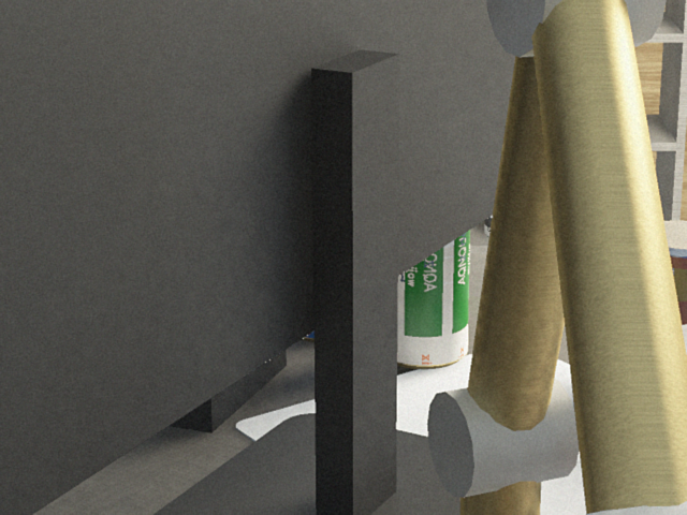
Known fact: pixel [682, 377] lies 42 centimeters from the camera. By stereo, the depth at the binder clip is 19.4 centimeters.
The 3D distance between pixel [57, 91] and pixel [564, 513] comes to 33.4 centimeters.
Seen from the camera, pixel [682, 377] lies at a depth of 42 centimeters.
